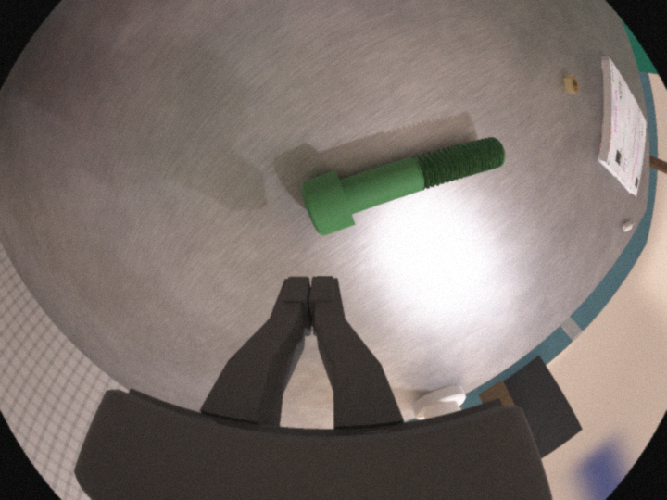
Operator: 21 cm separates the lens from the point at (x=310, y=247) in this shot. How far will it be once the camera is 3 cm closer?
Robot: 18 cm
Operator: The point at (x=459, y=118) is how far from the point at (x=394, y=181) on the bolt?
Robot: 10 cm
